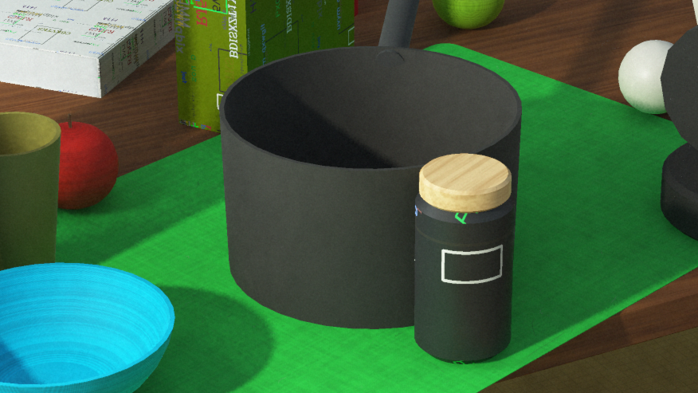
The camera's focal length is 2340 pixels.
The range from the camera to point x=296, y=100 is 5.4 feet.
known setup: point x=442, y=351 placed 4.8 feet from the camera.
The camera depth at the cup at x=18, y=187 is 5 feet.
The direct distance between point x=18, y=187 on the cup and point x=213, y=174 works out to 0.7 feet.
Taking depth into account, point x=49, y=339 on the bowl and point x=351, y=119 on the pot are 1 foot apart.
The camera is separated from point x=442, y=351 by 4.8 feet.
